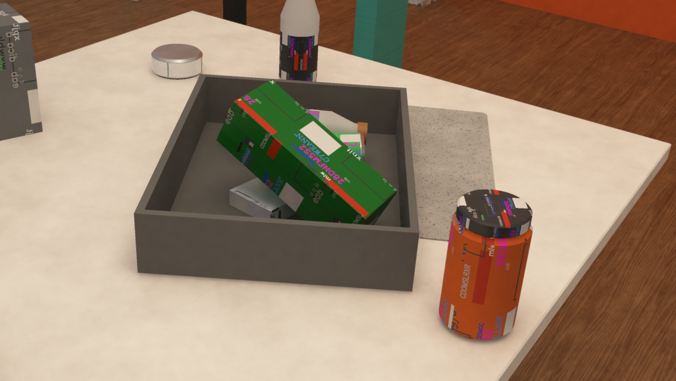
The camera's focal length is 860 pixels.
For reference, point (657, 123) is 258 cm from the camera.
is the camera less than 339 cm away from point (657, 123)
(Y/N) Y.
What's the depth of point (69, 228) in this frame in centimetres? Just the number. 84
